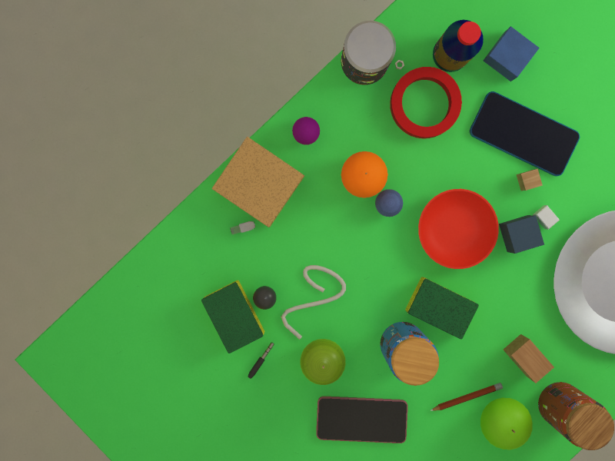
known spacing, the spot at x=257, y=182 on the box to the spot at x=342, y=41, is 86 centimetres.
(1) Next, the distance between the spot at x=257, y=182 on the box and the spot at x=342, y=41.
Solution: 86 centimetres
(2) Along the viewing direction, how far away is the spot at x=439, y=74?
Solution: 91 centimetres
